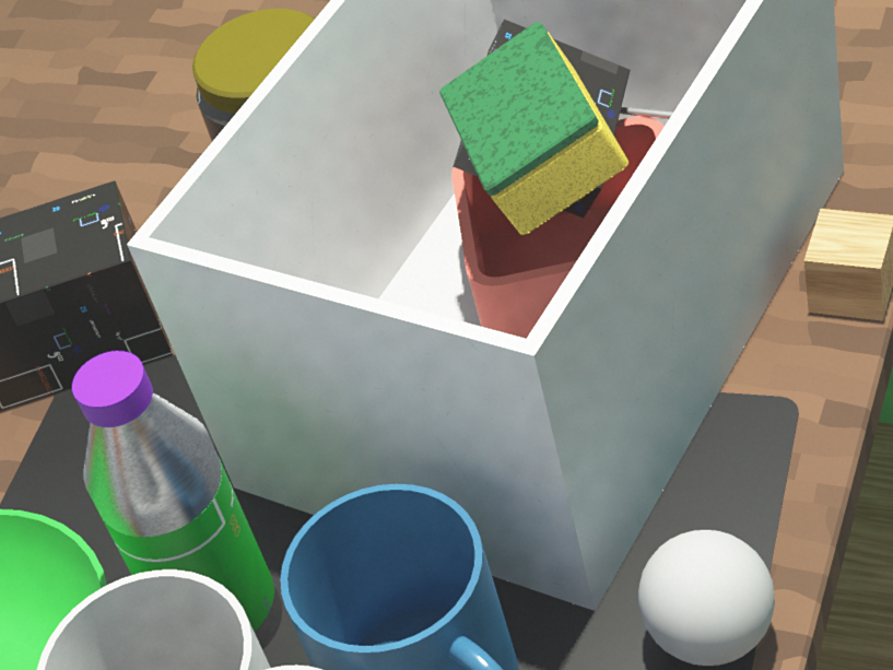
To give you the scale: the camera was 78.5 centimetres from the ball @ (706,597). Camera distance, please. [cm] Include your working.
Distance: about 78.5 cm (as stated)
Answer: 78.5 cm
